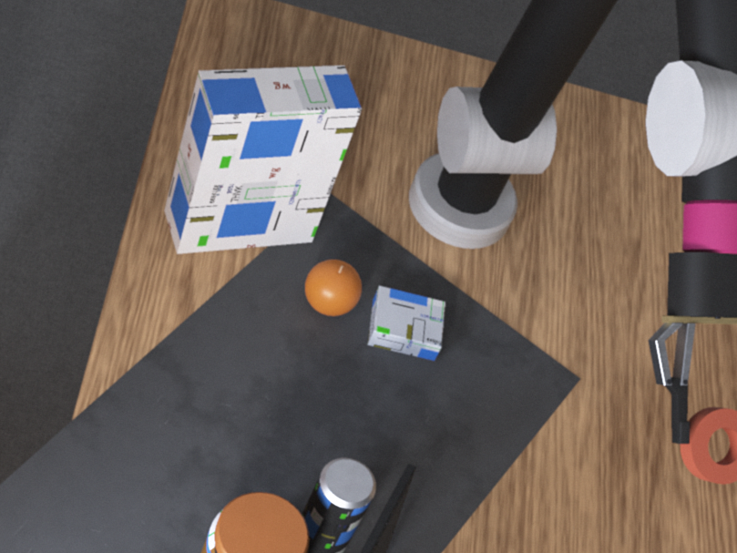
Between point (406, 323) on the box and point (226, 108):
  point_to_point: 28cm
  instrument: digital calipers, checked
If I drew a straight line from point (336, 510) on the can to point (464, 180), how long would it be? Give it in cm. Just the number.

43

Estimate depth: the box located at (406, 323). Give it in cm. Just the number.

145

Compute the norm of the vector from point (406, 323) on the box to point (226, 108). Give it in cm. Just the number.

28

